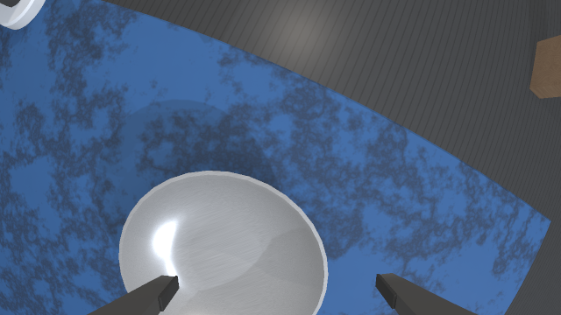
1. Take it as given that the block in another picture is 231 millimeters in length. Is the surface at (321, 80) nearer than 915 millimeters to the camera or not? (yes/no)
no
